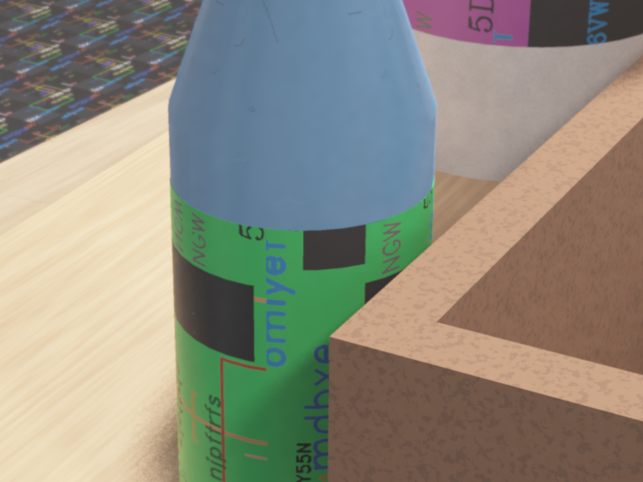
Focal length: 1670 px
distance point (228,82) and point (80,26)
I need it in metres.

In the real scene, point (228,82) and point (80,26) are separated by 2.711 m, point to point.

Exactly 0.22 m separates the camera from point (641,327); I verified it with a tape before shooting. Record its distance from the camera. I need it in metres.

The camera is separated from point (641,327) by 0.22 m.

